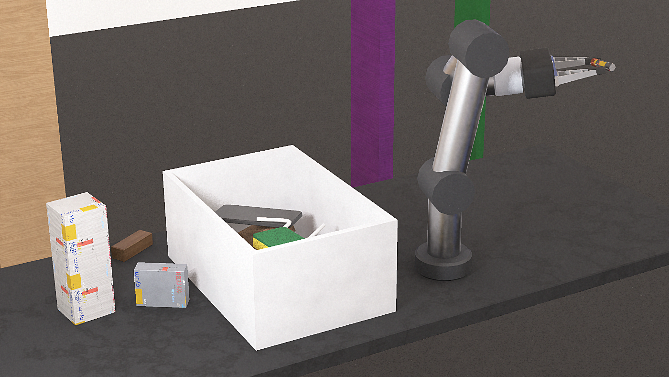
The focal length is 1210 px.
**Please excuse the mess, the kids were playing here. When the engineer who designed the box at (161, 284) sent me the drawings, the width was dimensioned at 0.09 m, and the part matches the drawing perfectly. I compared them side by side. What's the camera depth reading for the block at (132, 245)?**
Depth: 2.2 m.

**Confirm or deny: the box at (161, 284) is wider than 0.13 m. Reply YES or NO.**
NO

